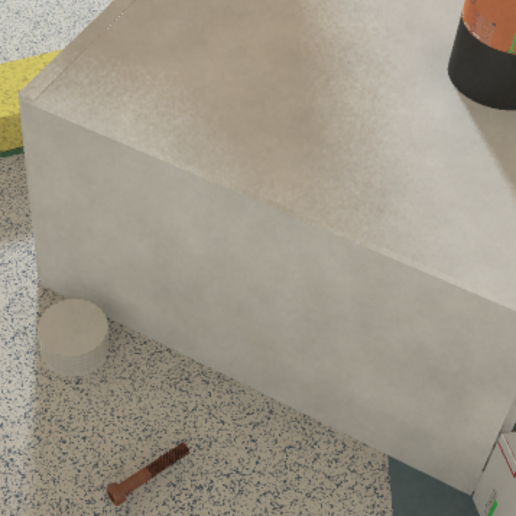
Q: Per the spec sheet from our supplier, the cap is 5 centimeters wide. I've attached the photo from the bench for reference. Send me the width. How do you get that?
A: True size ≈ 5.0 cm (your figure)
There's nothing to calculate: the width is 5.0 cm.
